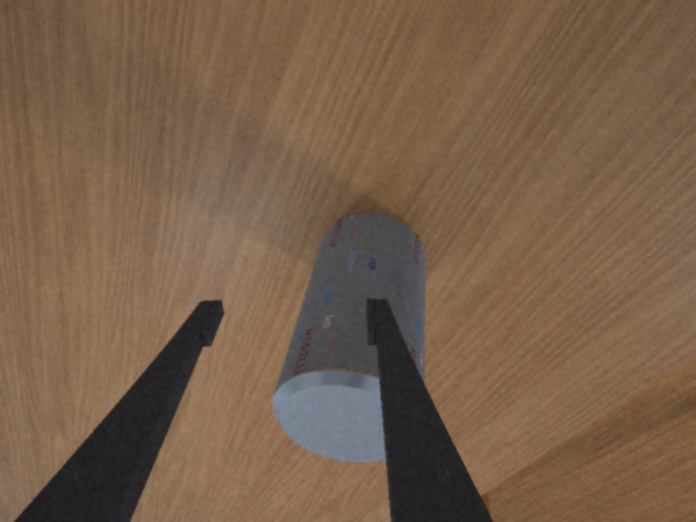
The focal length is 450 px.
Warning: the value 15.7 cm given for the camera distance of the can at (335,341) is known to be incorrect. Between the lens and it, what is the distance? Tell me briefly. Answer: 18.5 cm.
